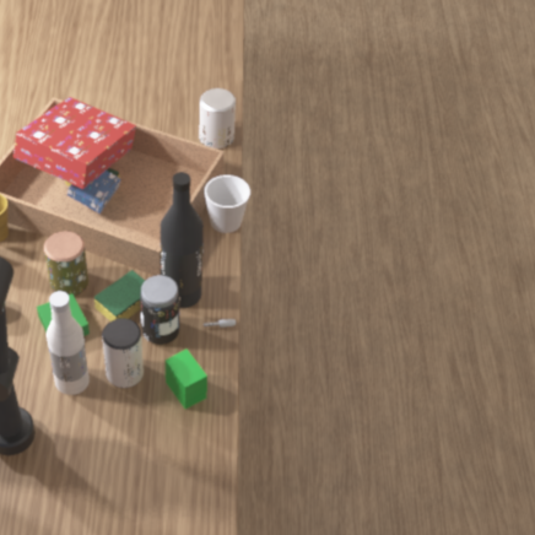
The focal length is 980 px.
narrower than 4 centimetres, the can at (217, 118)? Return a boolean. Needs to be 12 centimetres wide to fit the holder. False
